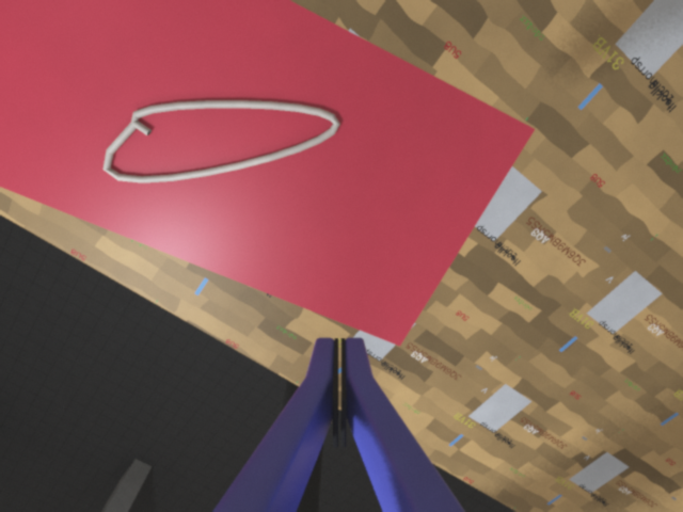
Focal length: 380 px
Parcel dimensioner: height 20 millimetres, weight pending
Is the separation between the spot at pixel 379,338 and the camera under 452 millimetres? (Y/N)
Y
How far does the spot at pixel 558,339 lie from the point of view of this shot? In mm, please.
Depth: 373 millimetres.
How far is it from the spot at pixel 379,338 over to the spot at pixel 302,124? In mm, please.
The distance is about 212 millimetres.
